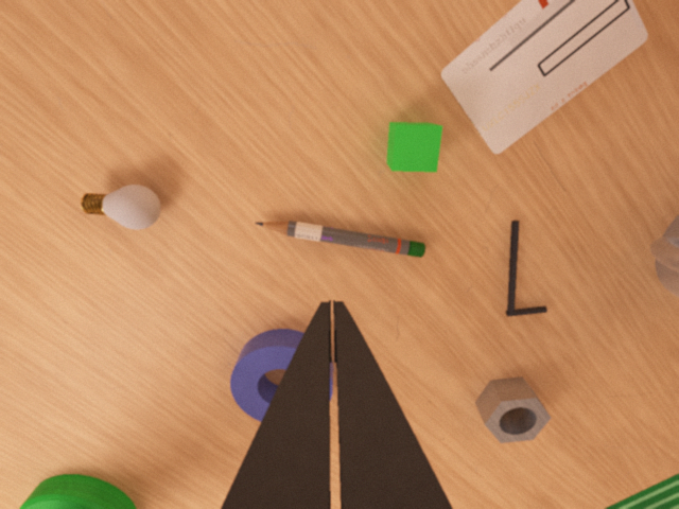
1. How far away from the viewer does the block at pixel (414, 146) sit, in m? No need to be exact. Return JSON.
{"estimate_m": 0.18}
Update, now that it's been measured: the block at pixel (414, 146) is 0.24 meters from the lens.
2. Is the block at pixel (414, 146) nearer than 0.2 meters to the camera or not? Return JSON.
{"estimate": false}
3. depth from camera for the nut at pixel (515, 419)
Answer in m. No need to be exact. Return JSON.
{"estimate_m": 0.36}
